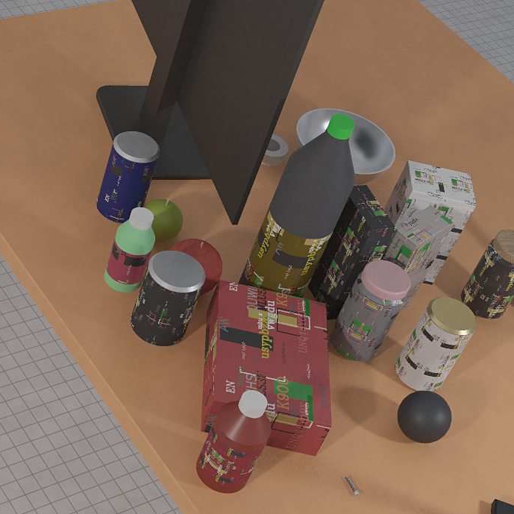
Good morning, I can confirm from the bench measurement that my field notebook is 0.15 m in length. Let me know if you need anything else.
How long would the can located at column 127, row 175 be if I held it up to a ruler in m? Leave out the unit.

0.13

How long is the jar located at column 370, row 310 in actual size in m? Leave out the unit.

0.14

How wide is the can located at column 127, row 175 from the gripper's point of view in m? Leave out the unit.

0.06

